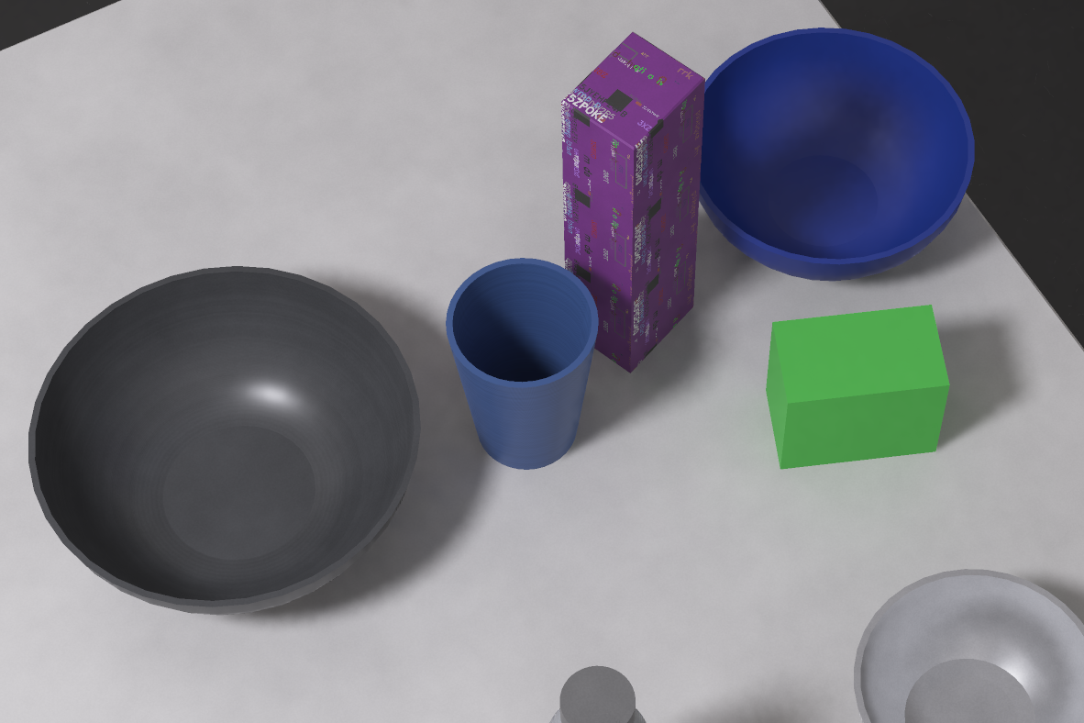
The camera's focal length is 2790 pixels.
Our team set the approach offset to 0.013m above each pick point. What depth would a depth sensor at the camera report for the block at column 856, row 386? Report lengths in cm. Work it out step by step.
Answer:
Real size ≈ 8.9 cm
Opposite edges: (766, 396), (948, 376)
Size in pixels = √((948 - 766)² + (396 - 376)²) = 183 px
Depth = focal length · real size / size in pixels = 2790 · 8.9 / 183 = 135.7 cm
